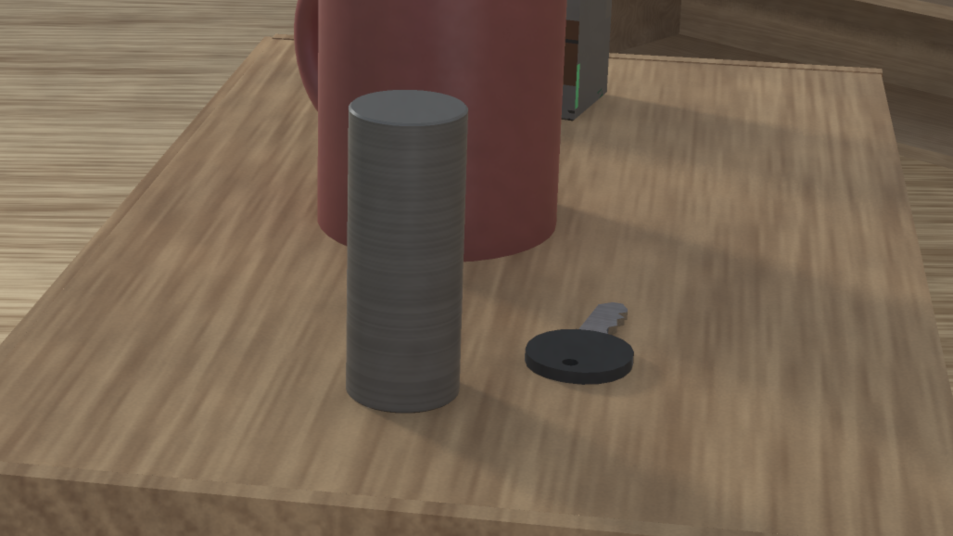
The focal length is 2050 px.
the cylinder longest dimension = 8 cm
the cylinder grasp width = 3 cm
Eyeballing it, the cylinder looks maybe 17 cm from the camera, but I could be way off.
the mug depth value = 55 cm
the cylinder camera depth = 47 cm
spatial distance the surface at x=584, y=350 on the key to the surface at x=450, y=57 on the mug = 9 cm
